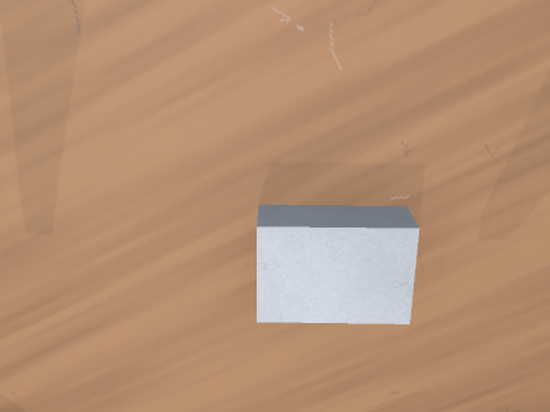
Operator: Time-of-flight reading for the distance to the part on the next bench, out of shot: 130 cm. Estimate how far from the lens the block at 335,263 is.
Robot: 12.6 cm.
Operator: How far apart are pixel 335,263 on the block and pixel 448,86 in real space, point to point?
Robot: 4.4 cm.
